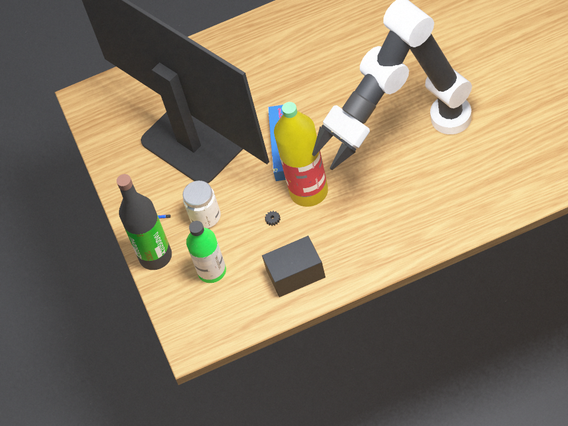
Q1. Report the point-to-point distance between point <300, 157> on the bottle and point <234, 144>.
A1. 0.31m

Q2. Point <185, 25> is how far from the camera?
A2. 4.67m

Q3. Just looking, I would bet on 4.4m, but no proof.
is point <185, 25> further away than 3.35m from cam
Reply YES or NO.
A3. YES

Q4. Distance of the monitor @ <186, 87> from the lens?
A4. 3.27m

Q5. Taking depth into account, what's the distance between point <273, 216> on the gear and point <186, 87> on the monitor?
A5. 0.34m

